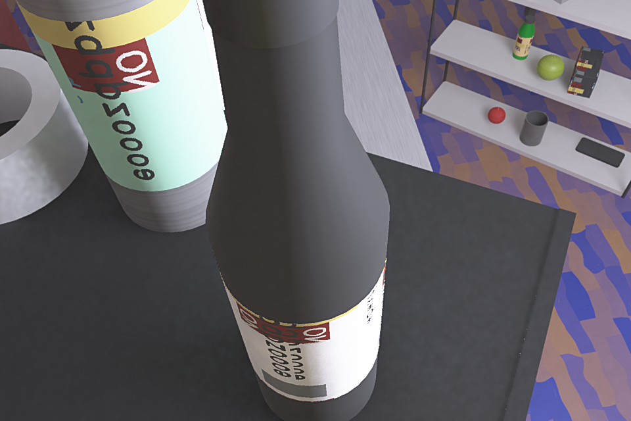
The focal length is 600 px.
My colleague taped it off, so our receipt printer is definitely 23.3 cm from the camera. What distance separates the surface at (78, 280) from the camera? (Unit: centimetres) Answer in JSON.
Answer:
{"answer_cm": 34.5}
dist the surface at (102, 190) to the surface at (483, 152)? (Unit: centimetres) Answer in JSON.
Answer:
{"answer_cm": 189.1}
